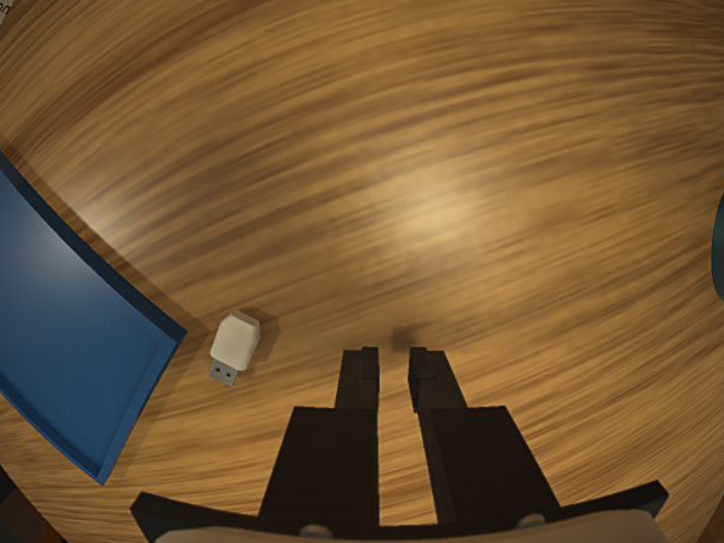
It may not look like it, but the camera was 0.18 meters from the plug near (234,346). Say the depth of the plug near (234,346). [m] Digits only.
0.18
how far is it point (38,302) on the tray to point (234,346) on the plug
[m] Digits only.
0.164
